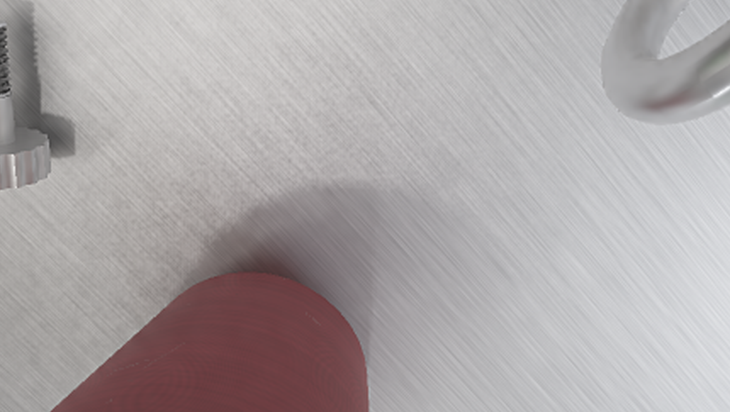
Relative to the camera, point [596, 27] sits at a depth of 22.4 cm.
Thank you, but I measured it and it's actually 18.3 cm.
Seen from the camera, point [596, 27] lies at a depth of 18.3 cm.
